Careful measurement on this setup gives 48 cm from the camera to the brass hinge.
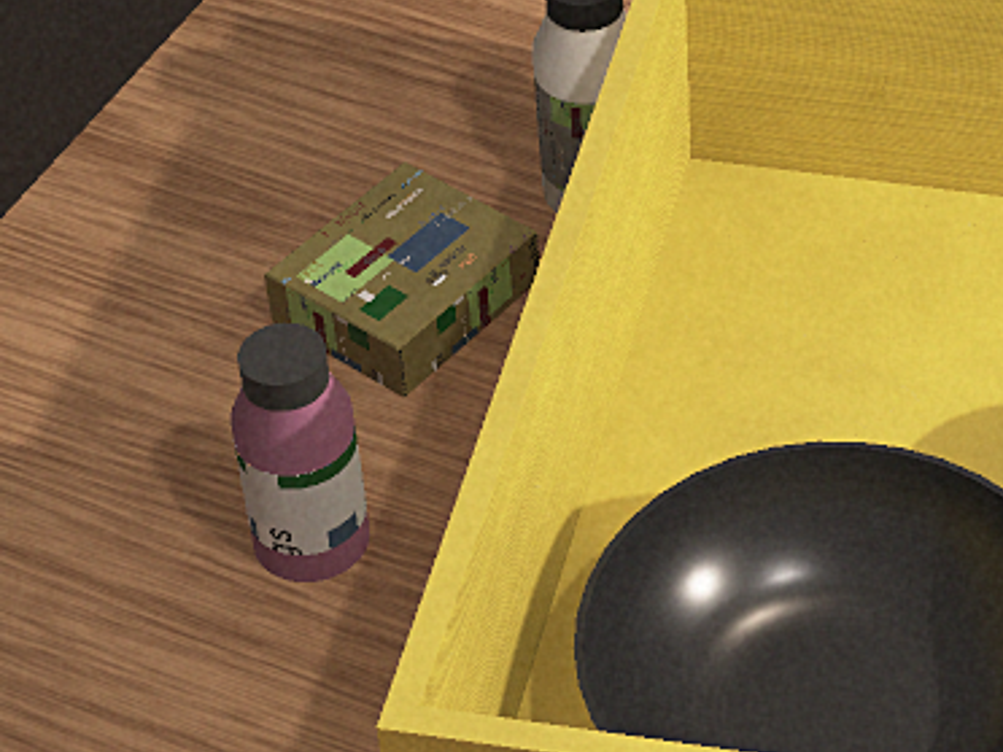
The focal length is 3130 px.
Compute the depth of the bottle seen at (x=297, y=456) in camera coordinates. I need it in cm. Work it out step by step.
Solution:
Real size ≈ 4.1 cm
Endpoints: (237, 462), (357, 442)
Size in pixels = √((357 − 237)² + (462 − 442)²) = 122 px
Depth = focal length × real size / size in pixels = 3130 × 4.1 / 122 = 105.2 cm
